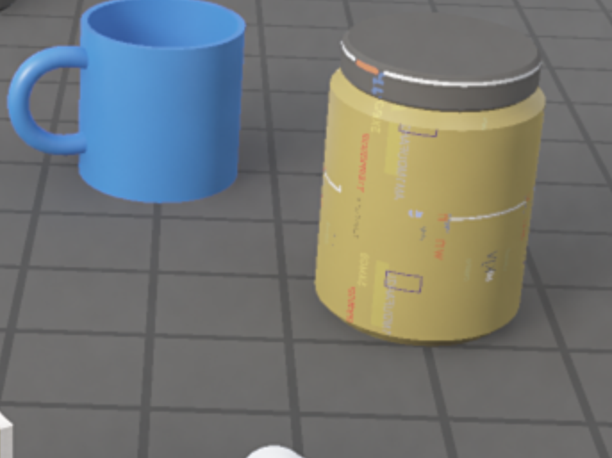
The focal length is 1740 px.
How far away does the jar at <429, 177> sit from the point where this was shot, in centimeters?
66.8

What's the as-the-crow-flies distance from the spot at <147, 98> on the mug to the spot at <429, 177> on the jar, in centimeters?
17.6

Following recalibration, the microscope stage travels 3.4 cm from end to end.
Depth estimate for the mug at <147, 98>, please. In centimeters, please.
79.1

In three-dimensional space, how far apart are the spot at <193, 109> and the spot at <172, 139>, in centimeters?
1.7

